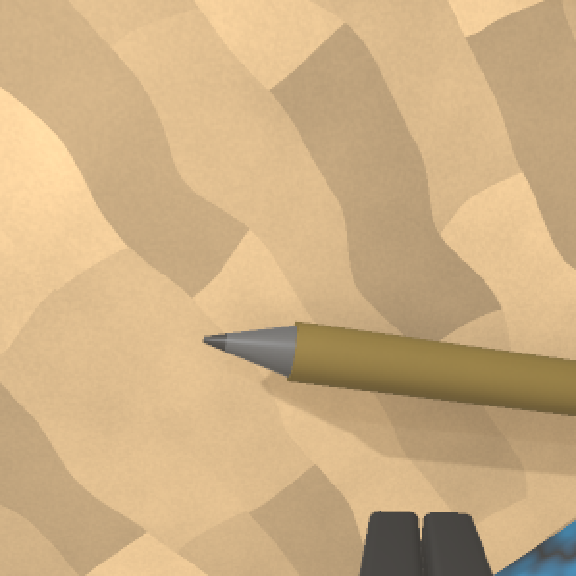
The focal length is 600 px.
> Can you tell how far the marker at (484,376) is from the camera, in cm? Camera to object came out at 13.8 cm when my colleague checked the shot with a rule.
13.8
